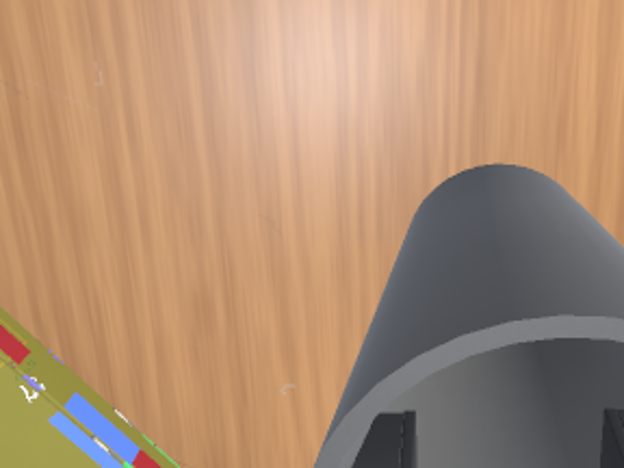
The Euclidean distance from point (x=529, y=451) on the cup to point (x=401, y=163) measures 3in.
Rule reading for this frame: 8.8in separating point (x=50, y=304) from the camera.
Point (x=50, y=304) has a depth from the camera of 8.8in.
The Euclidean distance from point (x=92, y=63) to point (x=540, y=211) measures 4.6in.
